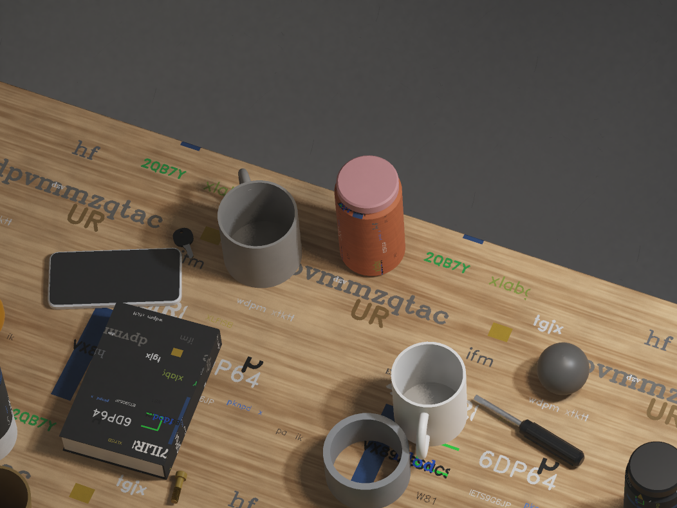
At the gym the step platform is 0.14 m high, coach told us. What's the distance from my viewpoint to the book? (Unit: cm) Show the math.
Actual span ≈ 17.7 cm
Endpoints: (110, 463), (170, 316)
Apparent span = √((170 - 110)² + (463 - 316)²) = 159 px
Focal length ≈ 3340 px
Distance from the camera = focal length × actual span / apparent span = 3340 × 17.7 / 159 = 371.8 cm
